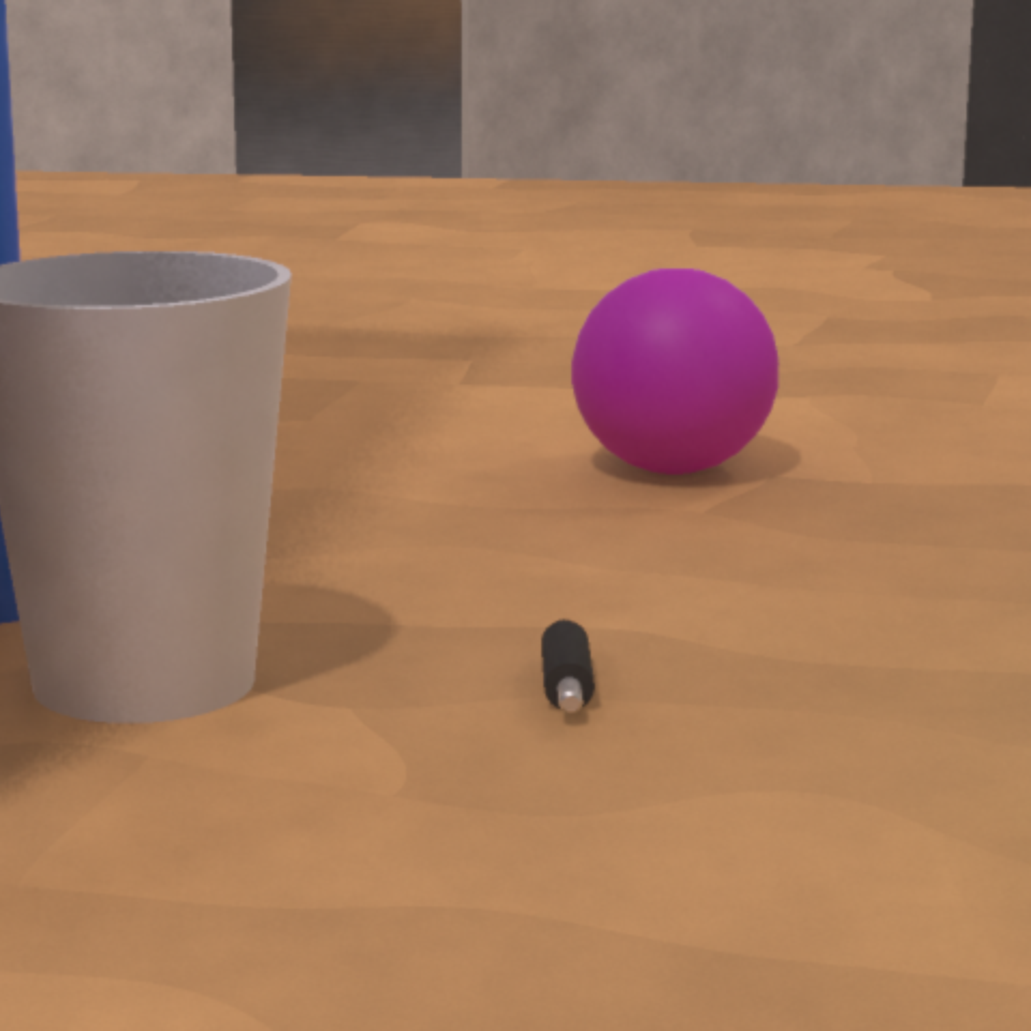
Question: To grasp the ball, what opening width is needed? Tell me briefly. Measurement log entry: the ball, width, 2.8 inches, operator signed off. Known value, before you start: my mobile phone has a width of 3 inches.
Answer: 2.8 inches wide.

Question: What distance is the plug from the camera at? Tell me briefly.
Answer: The depth is 23.1 inches.

